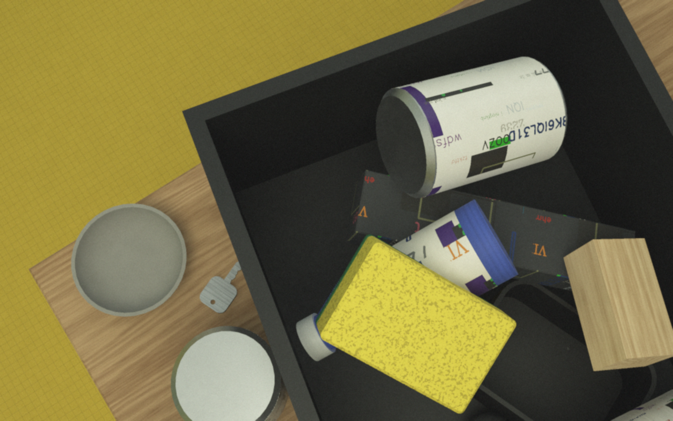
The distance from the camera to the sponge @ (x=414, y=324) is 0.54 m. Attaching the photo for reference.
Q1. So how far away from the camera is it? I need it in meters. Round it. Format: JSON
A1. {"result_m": 0.54}

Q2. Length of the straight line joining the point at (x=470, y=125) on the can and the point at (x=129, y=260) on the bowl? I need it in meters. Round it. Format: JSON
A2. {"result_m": 0.36}

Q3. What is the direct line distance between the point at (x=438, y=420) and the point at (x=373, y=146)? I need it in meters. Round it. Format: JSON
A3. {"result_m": 0.26}

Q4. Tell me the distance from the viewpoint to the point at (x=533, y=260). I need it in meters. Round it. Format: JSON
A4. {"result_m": 0.63}

